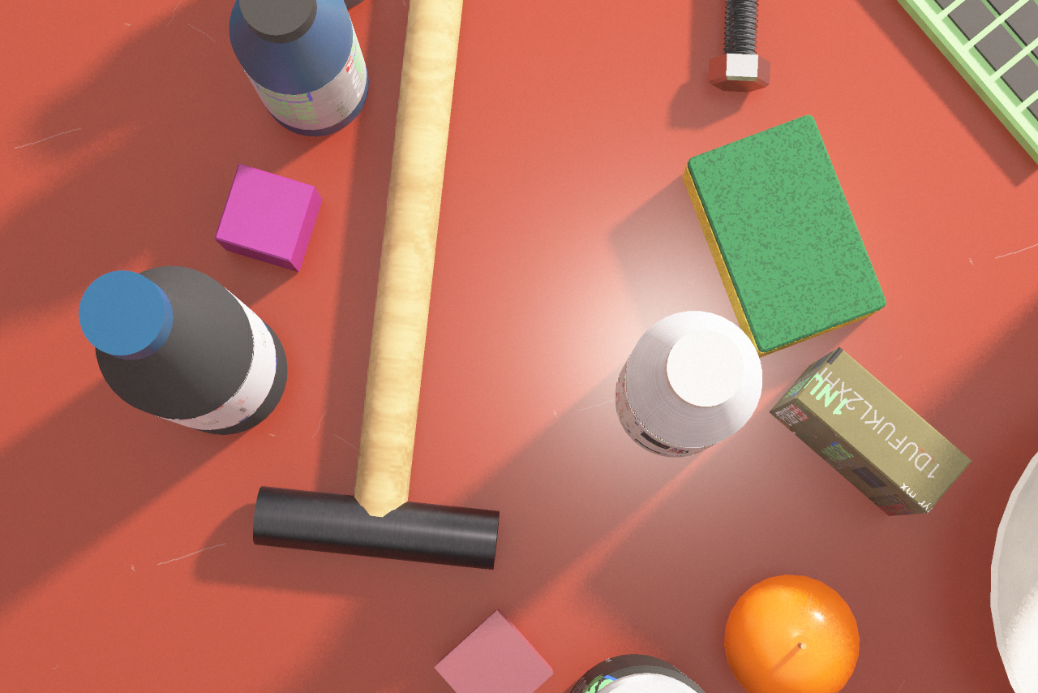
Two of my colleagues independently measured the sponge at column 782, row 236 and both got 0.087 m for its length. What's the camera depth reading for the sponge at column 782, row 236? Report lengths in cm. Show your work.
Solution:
Actual size = 8.7 cm (given)
Opposite edges: (745, 138), (821, 334)
Size in the image = √((821 - 745)² + (334 - 138)²) = 210 px
Focal length ≈ 1930 px
Distance from the camera = focal length × actual size / size in the image = 1930 × 8.7 / 210 = 80.0 cm
